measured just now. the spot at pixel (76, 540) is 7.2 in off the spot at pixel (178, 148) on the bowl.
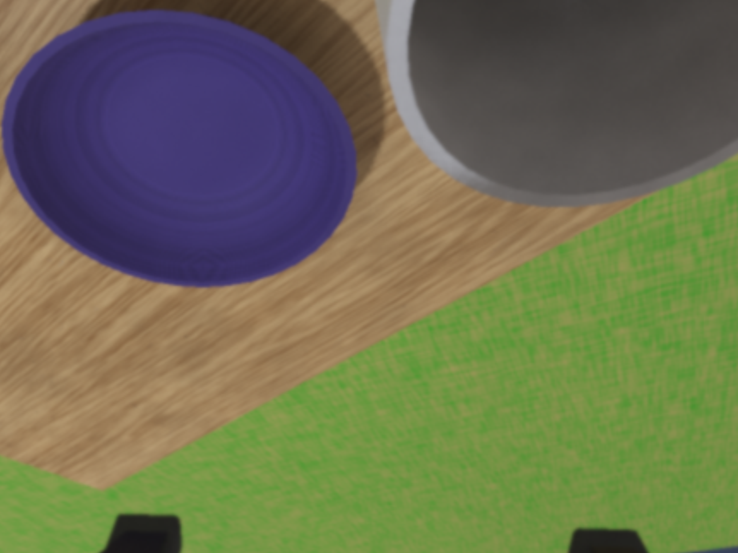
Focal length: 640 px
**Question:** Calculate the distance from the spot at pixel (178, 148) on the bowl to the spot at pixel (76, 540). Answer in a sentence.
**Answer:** I get 7.2 in.

